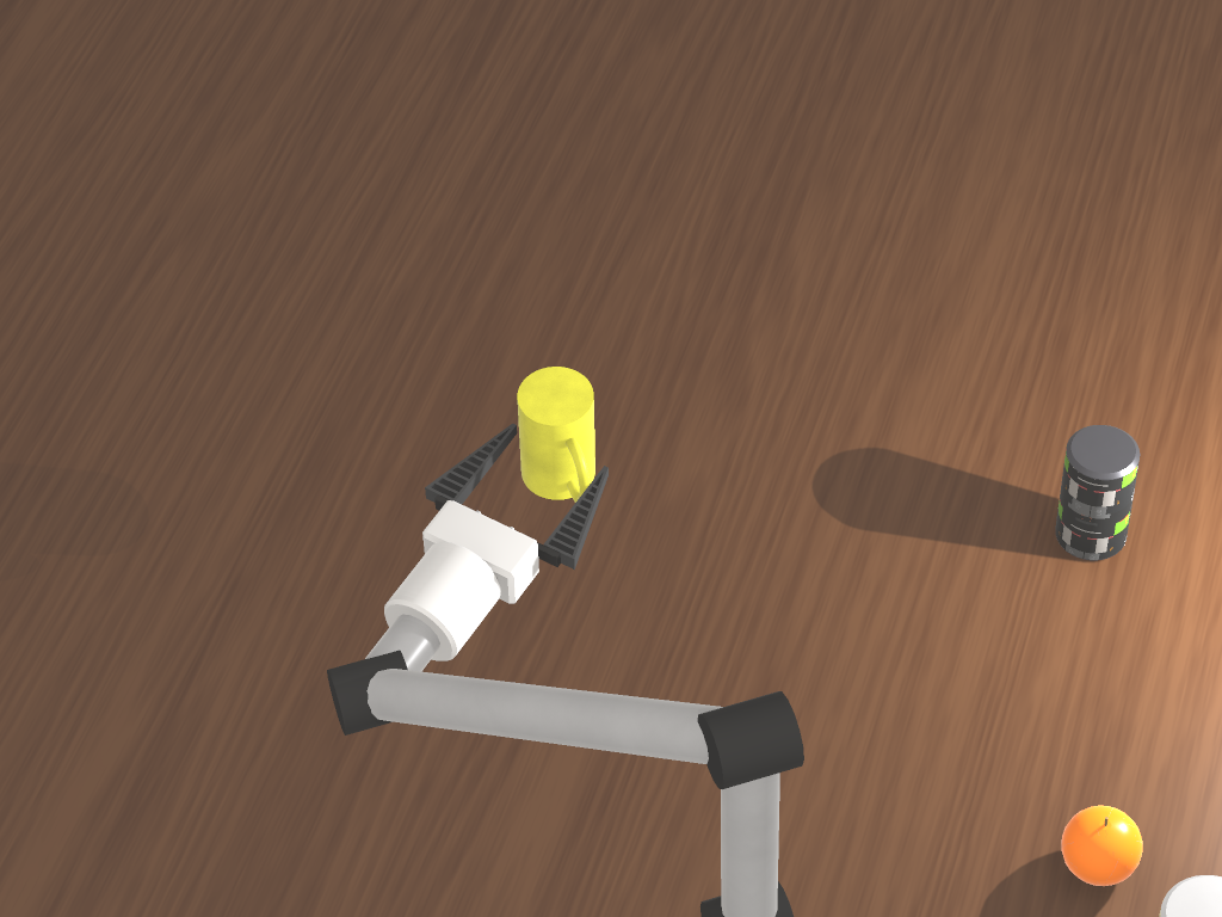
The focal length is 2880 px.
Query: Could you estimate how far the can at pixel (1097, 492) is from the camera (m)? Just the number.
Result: 2.59
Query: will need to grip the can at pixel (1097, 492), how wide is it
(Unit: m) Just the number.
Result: 0.06
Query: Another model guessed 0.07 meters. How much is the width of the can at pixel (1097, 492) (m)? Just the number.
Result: 0.06
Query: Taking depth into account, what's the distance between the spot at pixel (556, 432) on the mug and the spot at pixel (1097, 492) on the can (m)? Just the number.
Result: 0.49
